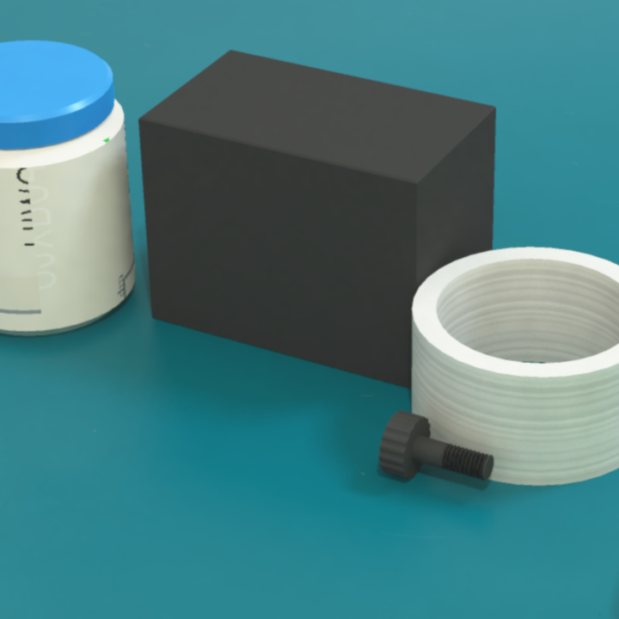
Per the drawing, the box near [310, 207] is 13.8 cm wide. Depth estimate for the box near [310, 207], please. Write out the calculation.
True size ≈ 13.8 cm (from the question)
Endpoints: (143, 181), (479, 253)
Size in pixels = √((479 − 143)² + (253 − 181)²) = 344 px
Focal length ≈ 2210 px
Distance from the camera = focal length × true size ÷ size in pixels = 2210 × 13.8 ÷ 344 = 88.7 cm
